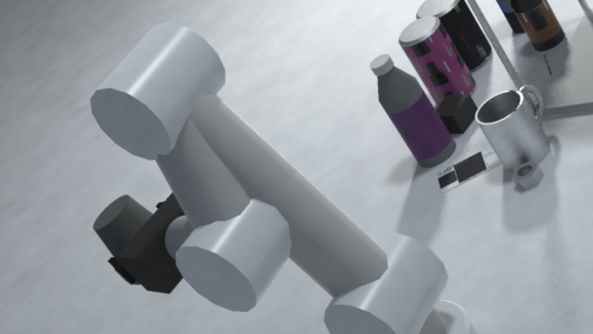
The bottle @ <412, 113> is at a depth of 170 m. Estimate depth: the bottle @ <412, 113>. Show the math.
170 m can't be right, so I'll go by the picture.
True span ≈ 17.3 cm
Endpoints: (377, 57), (442, 161)
Span in pixels = √((442 − 377)² + (161 − 57)²) = 123 px
Focal length ≈ 1260 px
Depth = focal length × true span / span in pixels = 1260 × 17.3 / 123 = 177.2 cm
